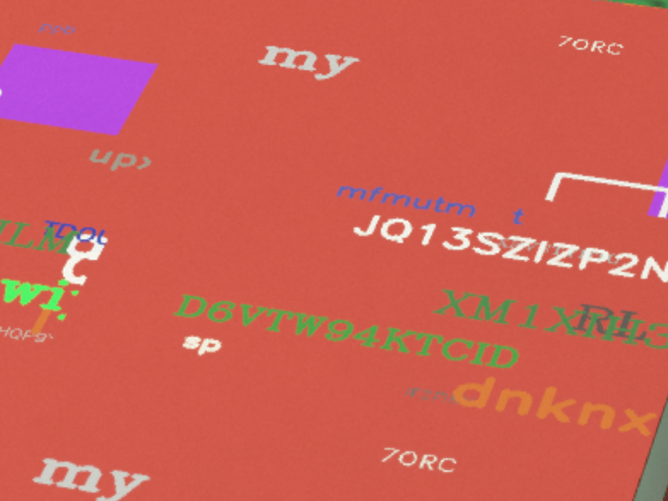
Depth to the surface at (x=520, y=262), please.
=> I'd estimate 45 cm.
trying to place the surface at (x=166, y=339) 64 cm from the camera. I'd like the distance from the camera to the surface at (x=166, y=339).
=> Depth: 44 cm.
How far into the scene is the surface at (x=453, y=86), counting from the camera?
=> The camera is 49 cm from the surface at (x=453, y=86).
